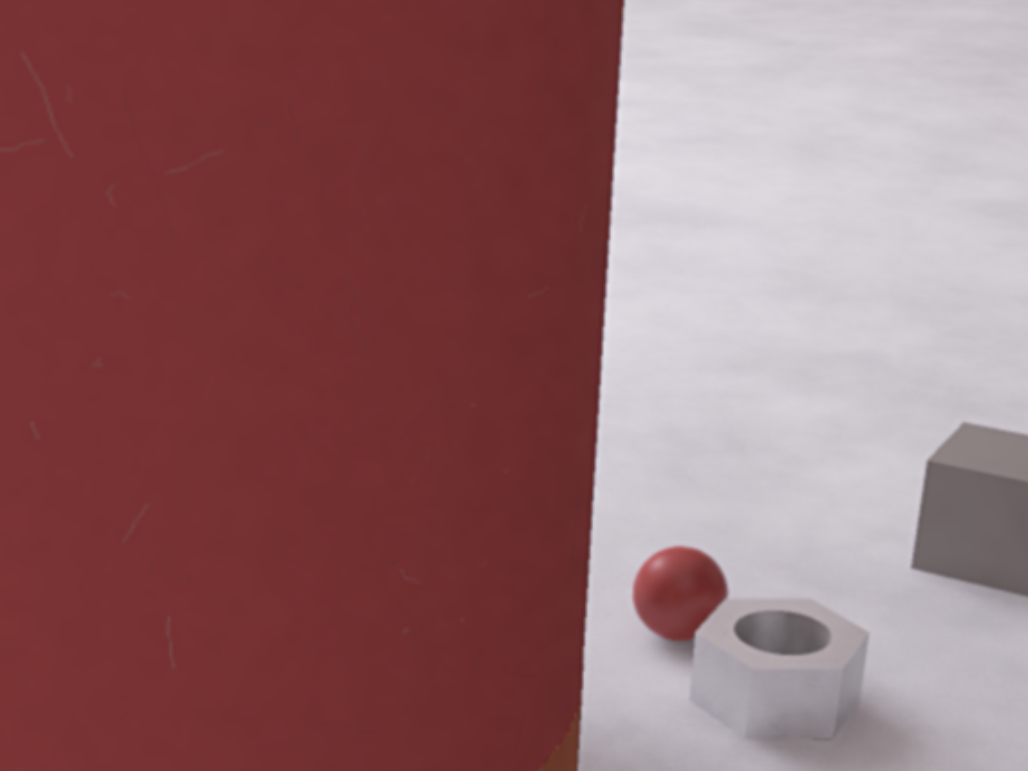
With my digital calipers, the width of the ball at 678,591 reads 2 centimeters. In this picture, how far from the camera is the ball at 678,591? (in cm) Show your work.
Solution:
True size ~ 2.0 cm, as given
Edges: (642, 563), (709, 616)
Apparent size = sqrt((709 - 642)**2 + (616 - 563)**2) = 85 px
Focal length ~ 1940 px
Distance = focal length * true size / apparent size = 1940 * 2.0 / 85 = 45.6 cm
